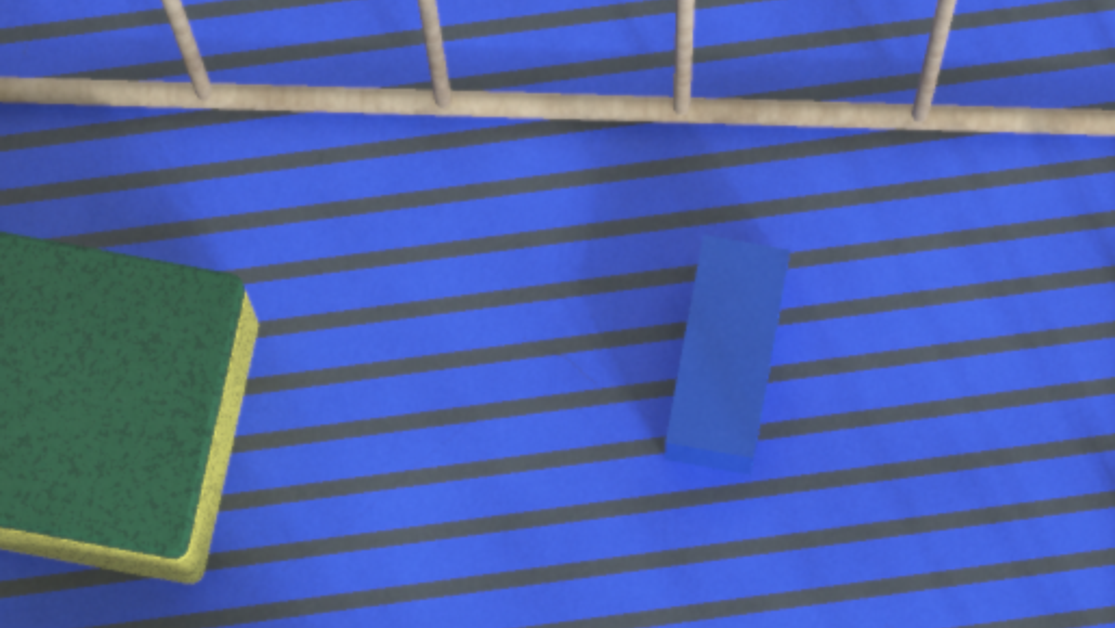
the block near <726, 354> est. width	0.018 metres
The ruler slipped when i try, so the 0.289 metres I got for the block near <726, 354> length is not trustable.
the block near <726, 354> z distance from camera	0.814 metres
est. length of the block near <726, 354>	0.046 metres
